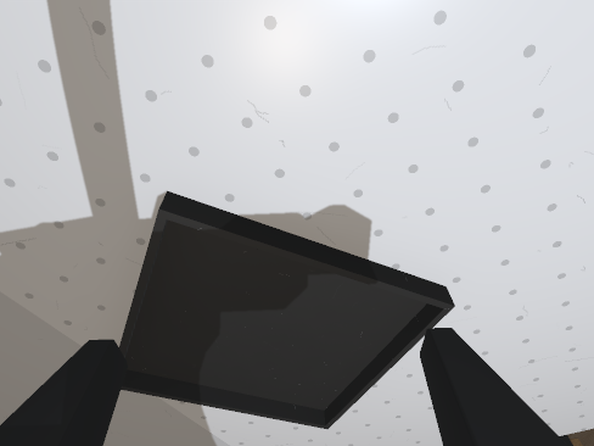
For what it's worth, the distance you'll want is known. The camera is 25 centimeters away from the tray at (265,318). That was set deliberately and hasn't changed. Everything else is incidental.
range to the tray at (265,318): 25 centimeters
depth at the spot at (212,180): 19.1 centimeters
